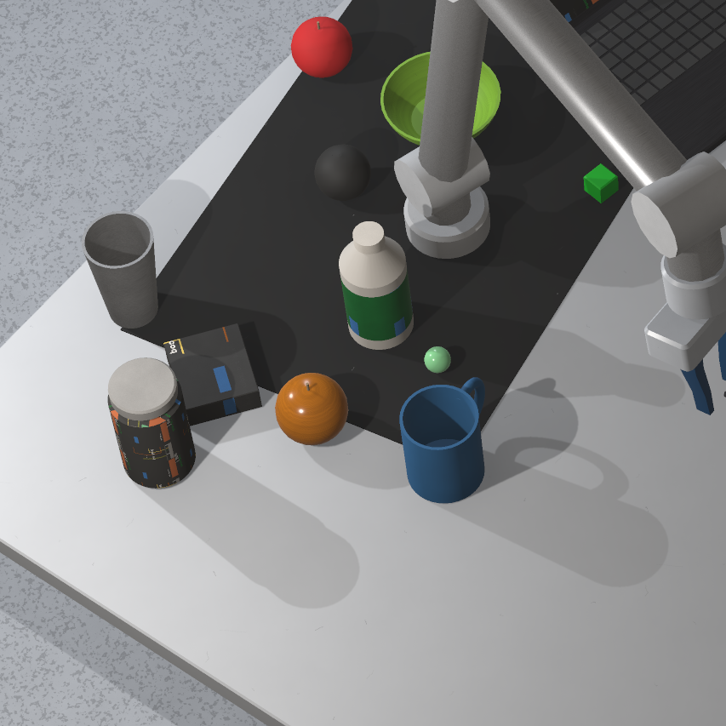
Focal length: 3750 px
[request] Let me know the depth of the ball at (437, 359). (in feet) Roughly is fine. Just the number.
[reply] 12
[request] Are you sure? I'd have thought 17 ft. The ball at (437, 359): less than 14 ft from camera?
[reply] yes
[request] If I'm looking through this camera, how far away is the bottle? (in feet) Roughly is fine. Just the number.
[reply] 12
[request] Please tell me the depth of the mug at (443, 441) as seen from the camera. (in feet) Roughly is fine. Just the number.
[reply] 12
